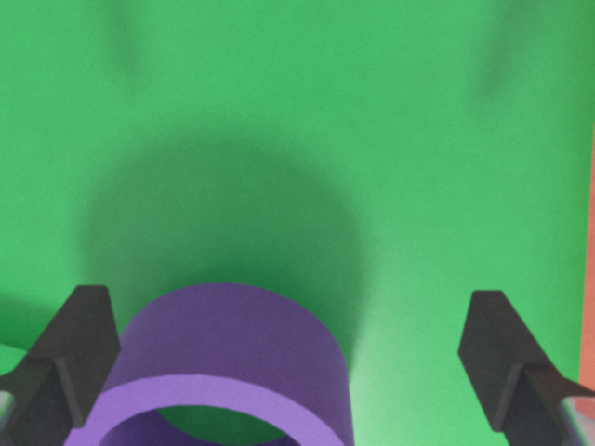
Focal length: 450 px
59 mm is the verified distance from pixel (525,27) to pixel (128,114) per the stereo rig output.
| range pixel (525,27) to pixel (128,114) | 59 mm |
